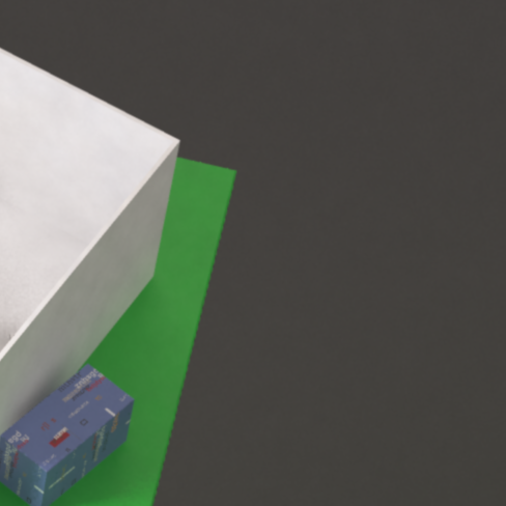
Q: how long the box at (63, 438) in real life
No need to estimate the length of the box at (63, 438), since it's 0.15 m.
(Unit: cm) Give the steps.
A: Real size ≈ 15.0 cm (your figure)
Answer: 15.0 cm
